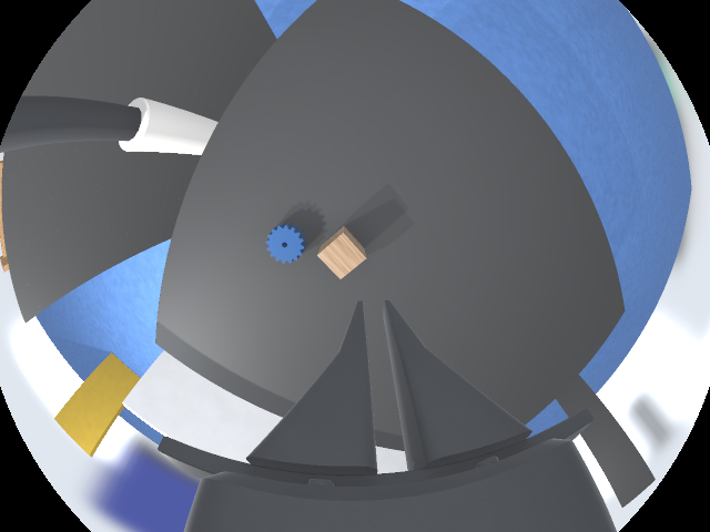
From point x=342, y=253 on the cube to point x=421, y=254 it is 11.1 centimetres.
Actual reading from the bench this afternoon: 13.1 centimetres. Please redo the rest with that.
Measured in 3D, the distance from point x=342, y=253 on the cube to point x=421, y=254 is 13.1 centimetres.
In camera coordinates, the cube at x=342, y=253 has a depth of 30.4 centimetres.
